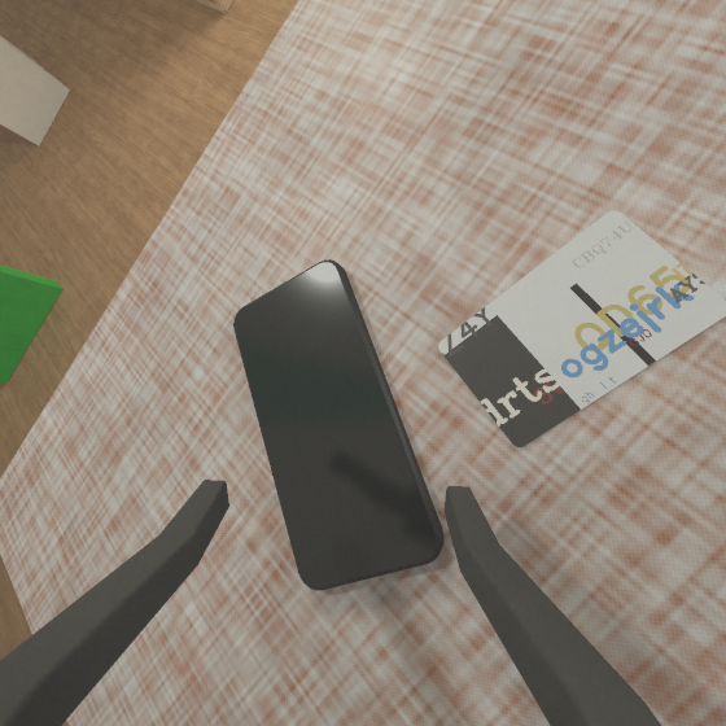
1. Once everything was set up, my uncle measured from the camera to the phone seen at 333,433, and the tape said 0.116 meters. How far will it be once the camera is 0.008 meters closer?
0.108 meters.
